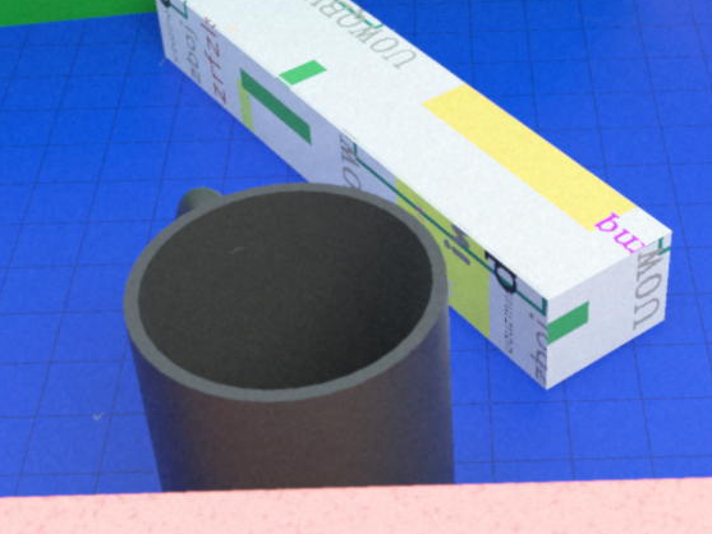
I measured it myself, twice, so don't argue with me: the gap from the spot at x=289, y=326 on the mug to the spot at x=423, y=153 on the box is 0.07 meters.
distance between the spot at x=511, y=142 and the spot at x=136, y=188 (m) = 0.1
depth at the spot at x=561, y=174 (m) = 0.32
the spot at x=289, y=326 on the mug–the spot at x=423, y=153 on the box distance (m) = 0.07
